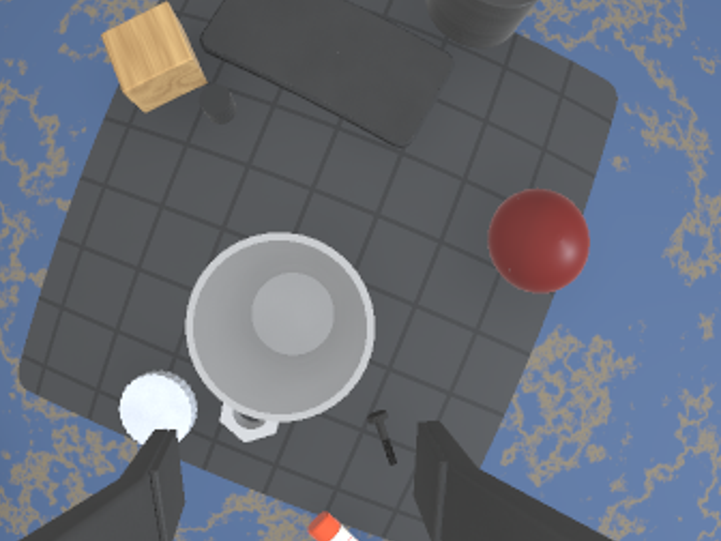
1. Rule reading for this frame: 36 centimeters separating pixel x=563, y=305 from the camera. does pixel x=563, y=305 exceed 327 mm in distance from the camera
Yes.
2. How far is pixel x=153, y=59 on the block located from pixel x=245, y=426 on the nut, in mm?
229 mm.
